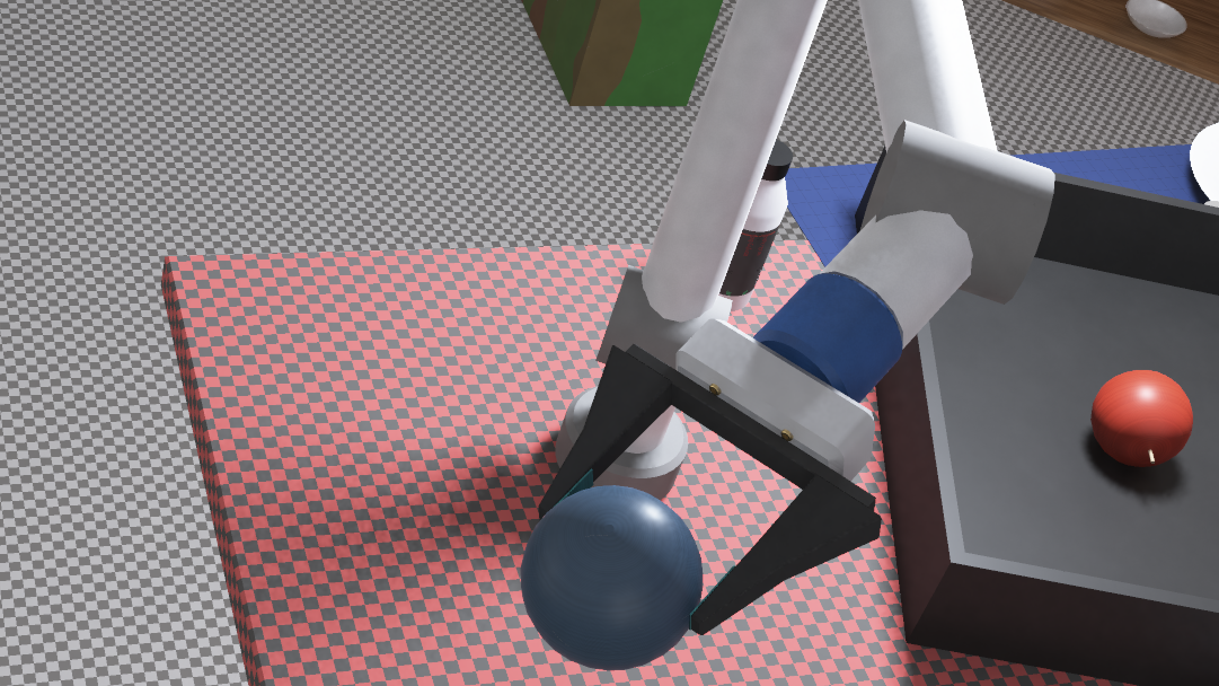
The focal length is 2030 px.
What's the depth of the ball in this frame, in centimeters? Approximately 71 cm.
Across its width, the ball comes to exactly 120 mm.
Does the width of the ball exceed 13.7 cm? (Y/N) N.
